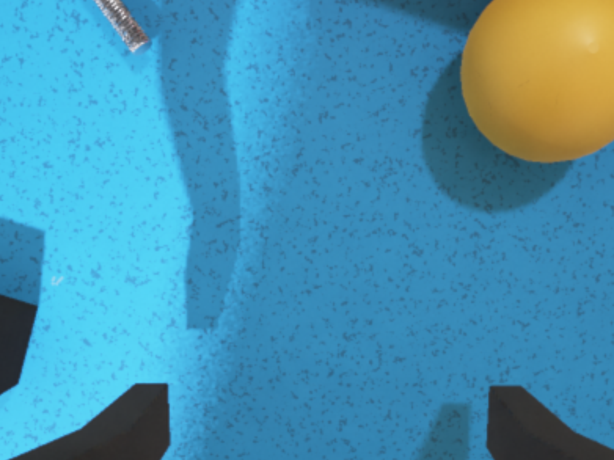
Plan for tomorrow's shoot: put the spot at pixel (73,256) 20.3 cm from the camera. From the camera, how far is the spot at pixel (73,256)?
Close to 16.8 cm.
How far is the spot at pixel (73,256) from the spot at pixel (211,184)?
About 4.4 cm, straight-line.
